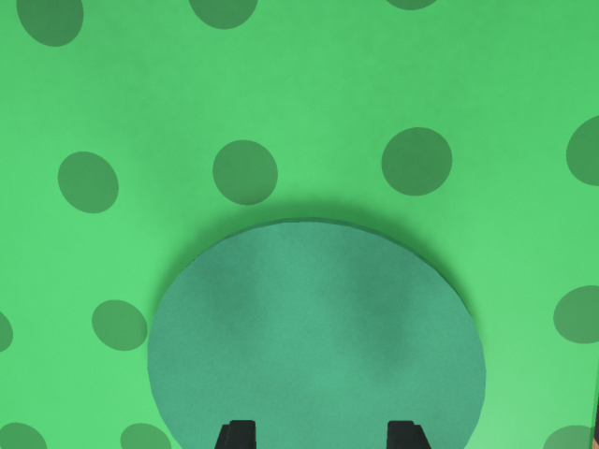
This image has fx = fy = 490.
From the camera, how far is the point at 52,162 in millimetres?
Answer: 125mm
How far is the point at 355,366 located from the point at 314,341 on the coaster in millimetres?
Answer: 13mm
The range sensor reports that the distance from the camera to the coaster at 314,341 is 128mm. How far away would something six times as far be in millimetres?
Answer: 768mm
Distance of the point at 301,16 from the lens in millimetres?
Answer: 108mm
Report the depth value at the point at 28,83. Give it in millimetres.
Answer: 119mm
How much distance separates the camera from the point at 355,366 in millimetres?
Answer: 129mm
